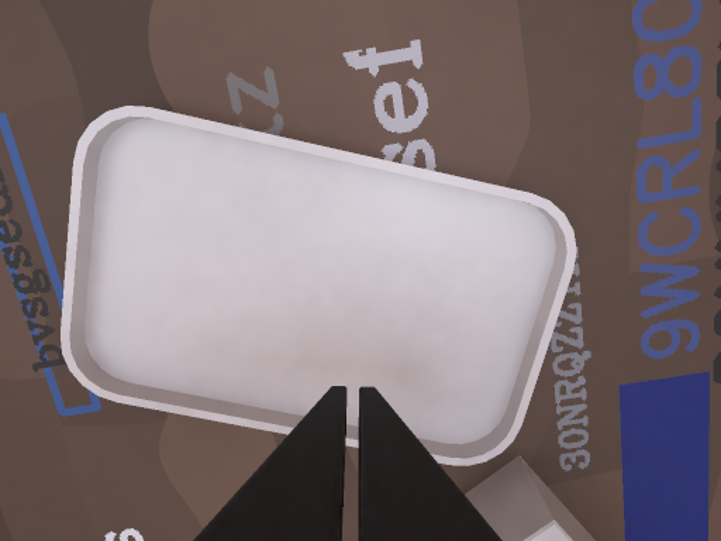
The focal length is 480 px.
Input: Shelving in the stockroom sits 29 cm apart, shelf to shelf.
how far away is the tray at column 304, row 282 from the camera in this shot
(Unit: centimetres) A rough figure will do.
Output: 17
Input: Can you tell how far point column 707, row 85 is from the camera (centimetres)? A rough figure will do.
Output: 16
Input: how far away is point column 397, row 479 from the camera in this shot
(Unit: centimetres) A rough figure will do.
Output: 9
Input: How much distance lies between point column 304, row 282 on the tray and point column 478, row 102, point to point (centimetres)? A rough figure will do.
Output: 8
